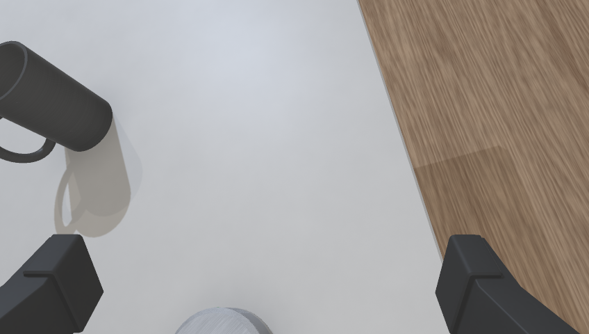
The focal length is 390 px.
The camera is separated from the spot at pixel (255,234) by 34.8 cm.
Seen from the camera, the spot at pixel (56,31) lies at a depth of 53 cm.
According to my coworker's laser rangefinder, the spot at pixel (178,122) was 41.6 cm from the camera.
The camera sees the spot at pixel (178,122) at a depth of 41.6 cm.
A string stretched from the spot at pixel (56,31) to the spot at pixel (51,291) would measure 54.9 cm.
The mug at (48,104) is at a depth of 37.3 cm.
